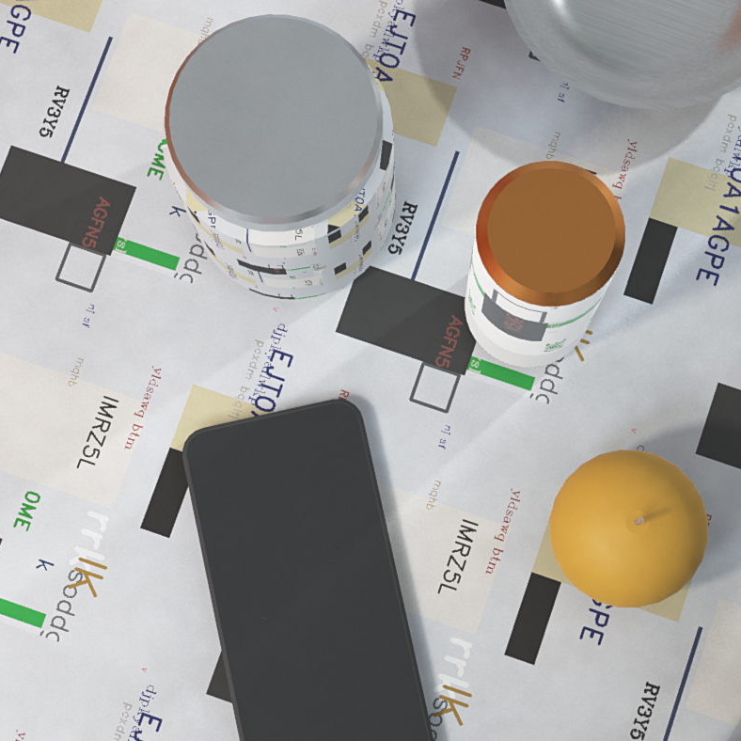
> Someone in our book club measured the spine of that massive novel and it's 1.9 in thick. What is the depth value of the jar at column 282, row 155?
25.3 in, roughly.
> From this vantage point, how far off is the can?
The camera is 24.6 in from the can.
